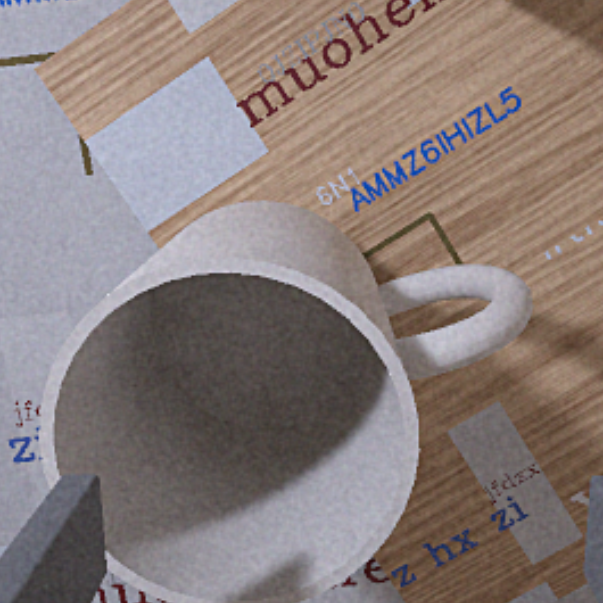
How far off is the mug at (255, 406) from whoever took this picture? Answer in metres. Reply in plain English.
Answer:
The distance between the lens and the mug at (255, 406) is 0.286 m.
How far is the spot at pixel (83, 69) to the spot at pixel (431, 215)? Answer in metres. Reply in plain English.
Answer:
A straight line from the spot at pixel (83, 69) to the spot at pixel (431, 215) would be 0.119 m long.
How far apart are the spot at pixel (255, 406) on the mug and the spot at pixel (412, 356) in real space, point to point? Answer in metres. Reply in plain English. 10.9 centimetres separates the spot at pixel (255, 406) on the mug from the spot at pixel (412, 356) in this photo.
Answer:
The Euclidean distance from the spot at pixel (255, 406) on the mug to the spot at pixel (412, 356) measures 0.109 m.
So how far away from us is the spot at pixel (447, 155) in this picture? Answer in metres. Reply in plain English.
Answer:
Along the camera's viewing axis, the spot at pixel (447, 155) is 0.271 m out.
